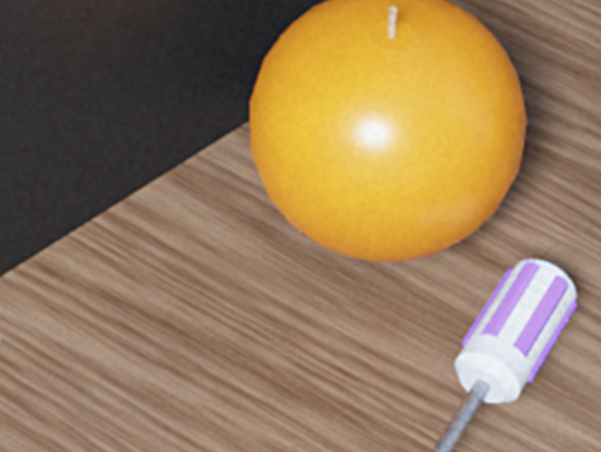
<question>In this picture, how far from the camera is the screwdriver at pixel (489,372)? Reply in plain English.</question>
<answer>Close to 627 millimetres.</answer>
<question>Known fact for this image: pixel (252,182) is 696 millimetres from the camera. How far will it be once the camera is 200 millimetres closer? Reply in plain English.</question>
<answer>That comes to 496 millimetres.</answer>
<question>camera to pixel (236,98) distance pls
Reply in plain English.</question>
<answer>699 millimetres from the camera.</answer>
